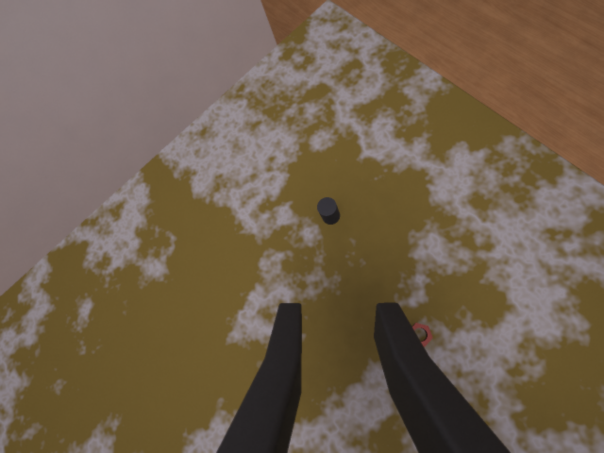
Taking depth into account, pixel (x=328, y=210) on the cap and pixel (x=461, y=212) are 11.3 cm apart.
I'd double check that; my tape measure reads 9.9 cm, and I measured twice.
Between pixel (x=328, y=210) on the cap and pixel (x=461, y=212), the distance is 9.9 cm.
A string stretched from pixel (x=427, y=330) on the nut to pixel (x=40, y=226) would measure 54.9 cm.
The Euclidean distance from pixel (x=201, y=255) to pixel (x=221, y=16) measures 35.6 cm.
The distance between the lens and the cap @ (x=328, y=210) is 26.1 cm.
